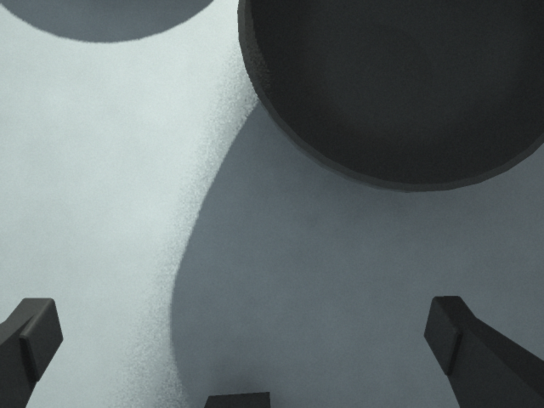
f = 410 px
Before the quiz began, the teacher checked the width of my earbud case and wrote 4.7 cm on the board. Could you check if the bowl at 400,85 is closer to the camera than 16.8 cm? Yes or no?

No.

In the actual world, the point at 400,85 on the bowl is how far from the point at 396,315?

12.4 cm.

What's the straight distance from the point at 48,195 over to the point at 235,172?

9.9 cm.

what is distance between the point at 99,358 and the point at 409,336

15.8 cm.

